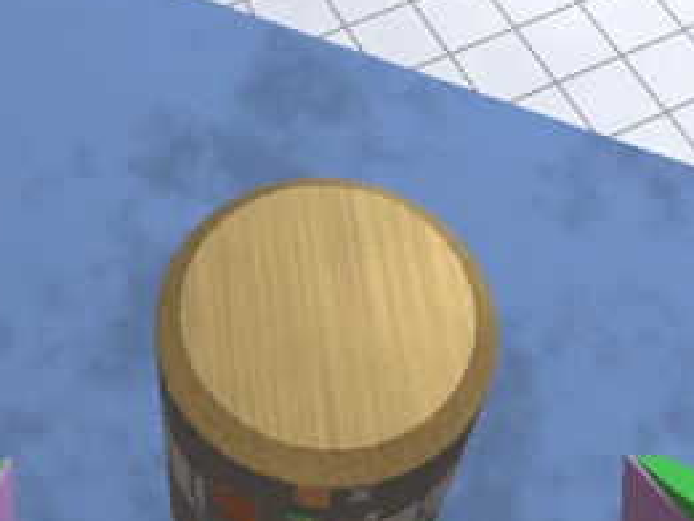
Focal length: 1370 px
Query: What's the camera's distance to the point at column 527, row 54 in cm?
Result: 40.8 centimetres
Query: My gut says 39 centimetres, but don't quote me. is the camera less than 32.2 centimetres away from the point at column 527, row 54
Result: no
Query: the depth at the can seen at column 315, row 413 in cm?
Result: 20.1 centimetres
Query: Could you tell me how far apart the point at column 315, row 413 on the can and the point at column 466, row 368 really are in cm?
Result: 2.4 centimetres
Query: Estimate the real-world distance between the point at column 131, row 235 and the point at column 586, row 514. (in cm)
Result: 13.6 centimetres
